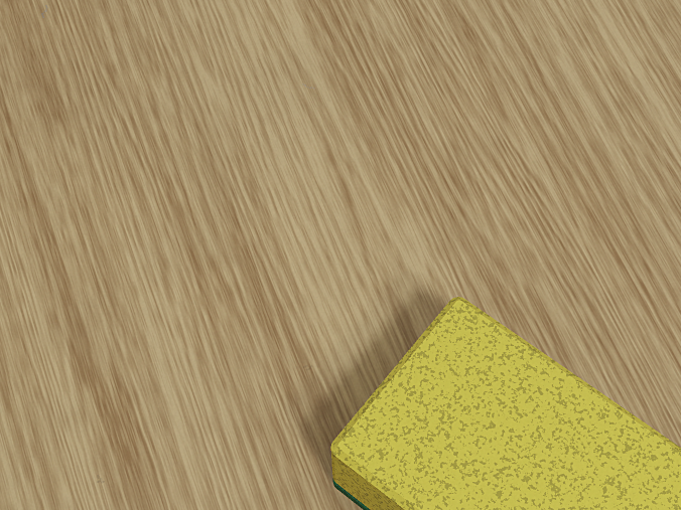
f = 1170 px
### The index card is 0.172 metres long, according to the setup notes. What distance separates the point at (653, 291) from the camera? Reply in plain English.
It's about 0.393 metres away.

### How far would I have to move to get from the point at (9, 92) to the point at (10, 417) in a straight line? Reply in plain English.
Approximately 0.128 metres.

